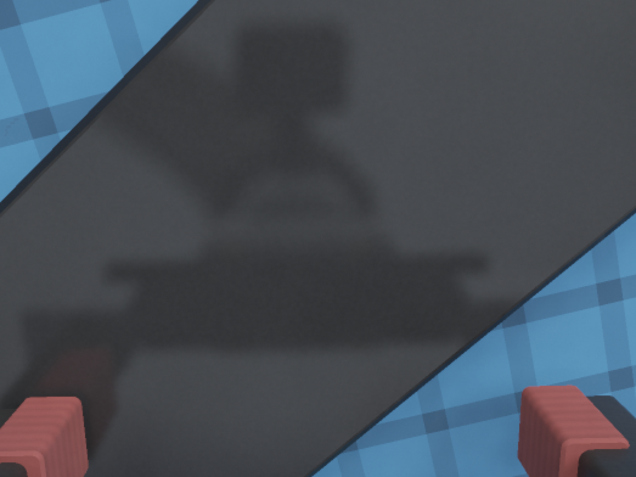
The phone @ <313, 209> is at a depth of 9.9 cm.
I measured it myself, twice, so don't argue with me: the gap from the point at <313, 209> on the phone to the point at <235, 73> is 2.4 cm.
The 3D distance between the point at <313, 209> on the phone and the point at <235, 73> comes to 2.4 cm.
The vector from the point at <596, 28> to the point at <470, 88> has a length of 2 cm.
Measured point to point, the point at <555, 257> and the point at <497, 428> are 3.7 cm apart.
